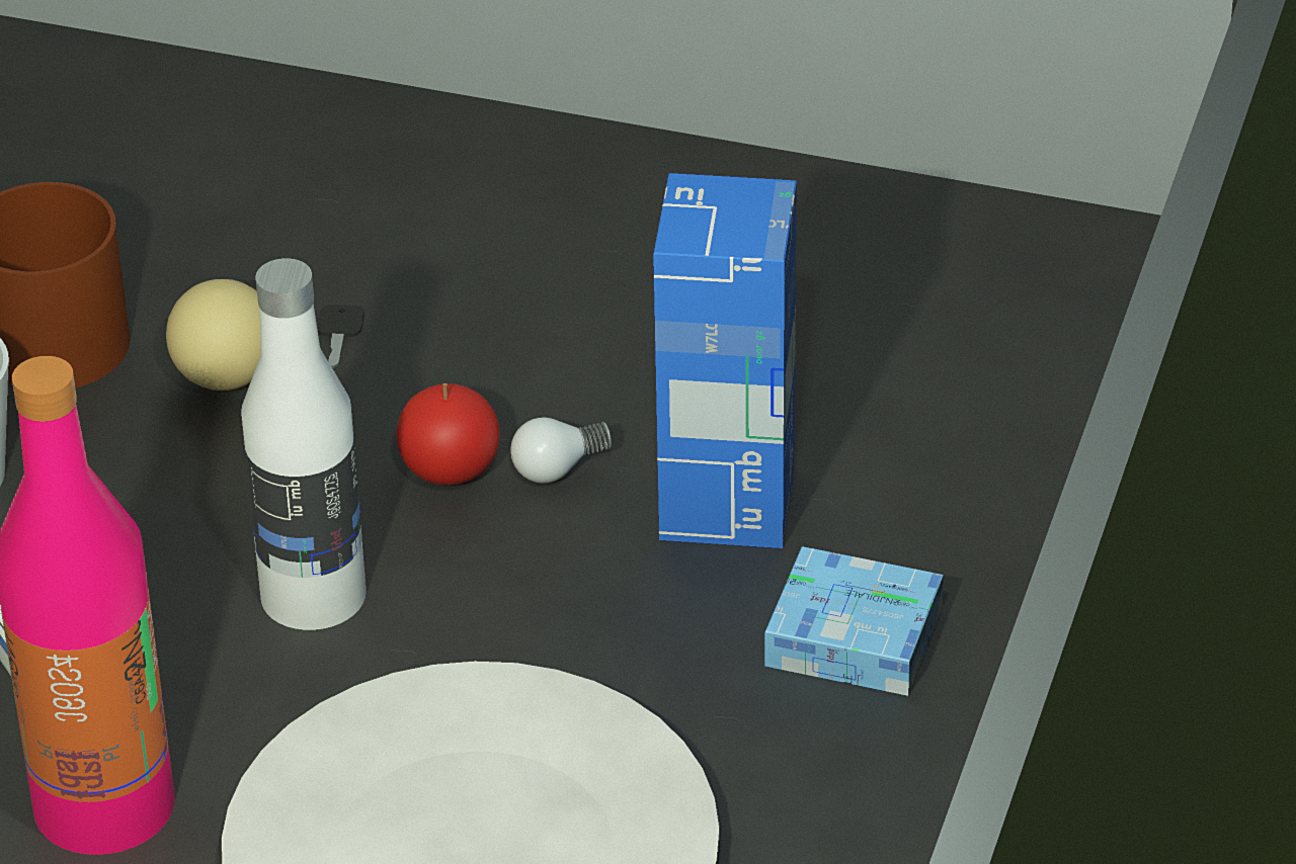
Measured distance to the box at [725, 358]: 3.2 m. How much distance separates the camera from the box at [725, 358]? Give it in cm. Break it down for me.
Distance = 320.0 cm (from the question)
So the depth is 320.0 cm.
